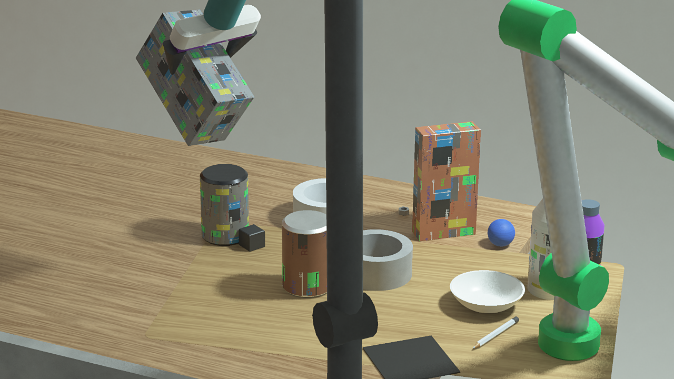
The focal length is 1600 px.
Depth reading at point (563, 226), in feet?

6.8 ft.

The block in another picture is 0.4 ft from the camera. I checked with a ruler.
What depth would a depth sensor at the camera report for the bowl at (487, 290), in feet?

7.7 ft.

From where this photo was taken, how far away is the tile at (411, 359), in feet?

7.1 ft.

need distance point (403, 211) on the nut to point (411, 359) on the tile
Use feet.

1.5 ft.

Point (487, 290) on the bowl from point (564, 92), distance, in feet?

1.5 ft.

